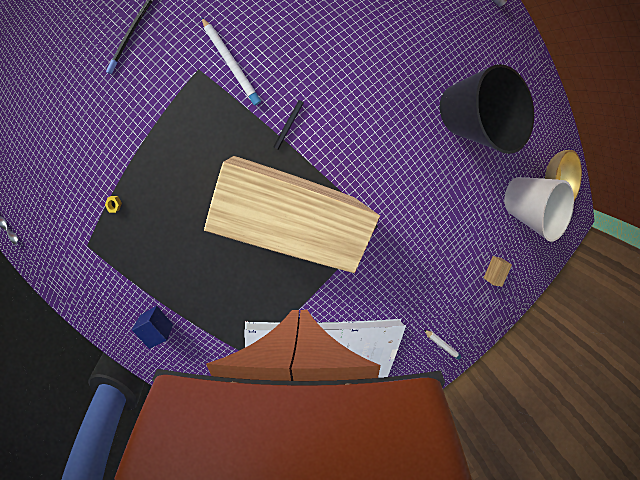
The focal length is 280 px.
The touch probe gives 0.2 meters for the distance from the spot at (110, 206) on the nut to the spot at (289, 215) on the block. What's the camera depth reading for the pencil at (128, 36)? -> 0.18 meters
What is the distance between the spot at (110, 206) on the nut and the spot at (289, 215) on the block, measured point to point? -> 0.2 meters
